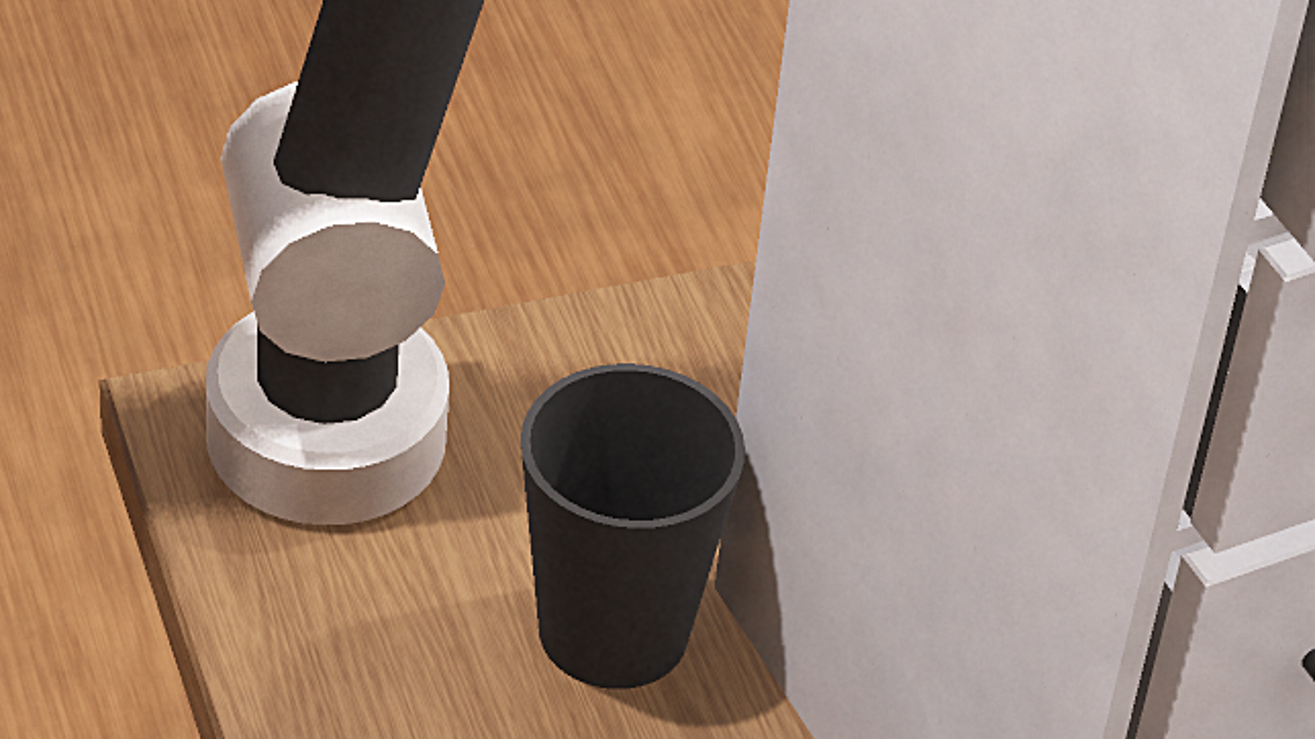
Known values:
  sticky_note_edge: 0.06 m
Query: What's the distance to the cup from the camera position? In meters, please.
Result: 1.33 m
